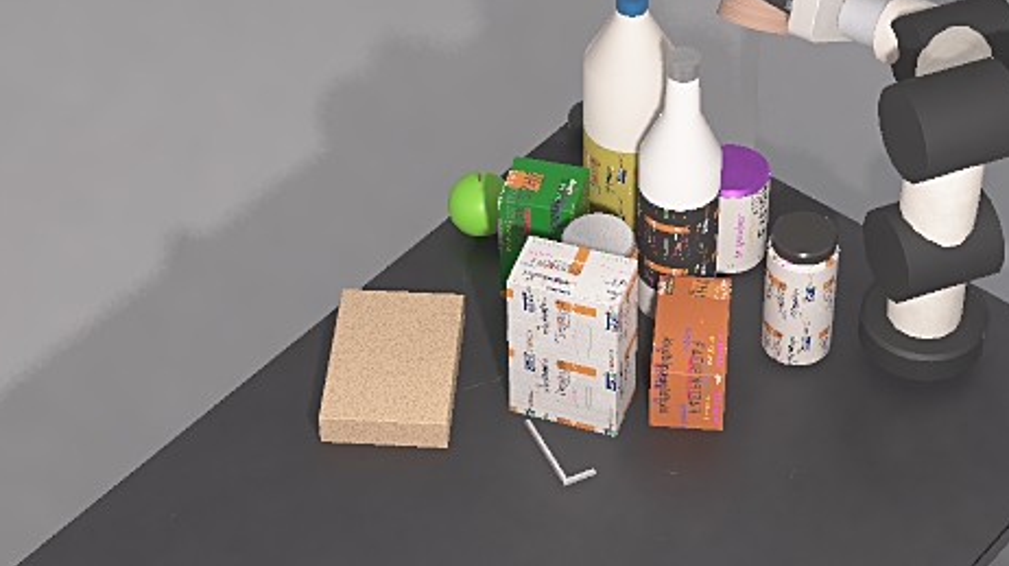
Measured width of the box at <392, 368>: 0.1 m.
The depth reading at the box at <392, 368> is 2 m.
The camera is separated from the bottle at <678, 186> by 2 m.
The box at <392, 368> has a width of 0.1 m.
